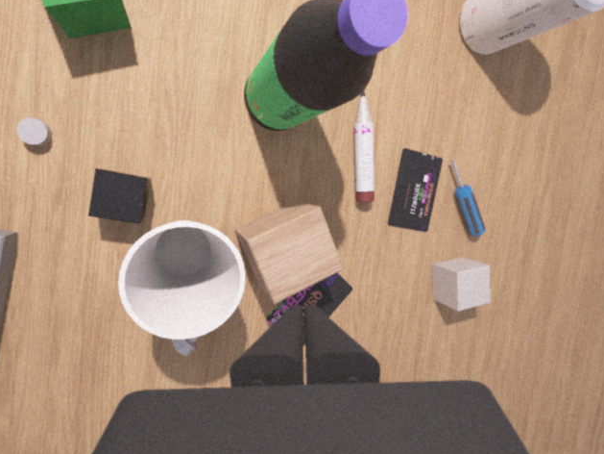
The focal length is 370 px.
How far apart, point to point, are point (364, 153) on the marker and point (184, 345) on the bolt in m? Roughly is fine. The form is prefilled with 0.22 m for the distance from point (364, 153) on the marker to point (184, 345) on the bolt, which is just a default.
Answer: 0.25
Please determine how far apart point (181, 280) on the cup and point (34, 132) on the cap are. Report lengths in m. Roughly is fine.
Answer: 0.16
